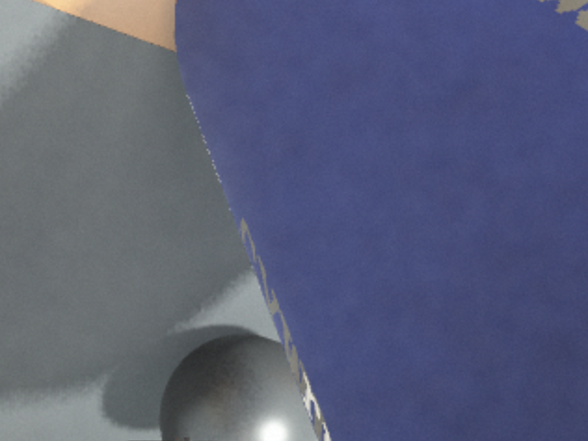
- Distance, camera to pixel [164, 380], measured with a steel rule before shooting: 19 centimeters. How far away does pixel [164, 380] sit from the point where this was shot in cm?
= 19
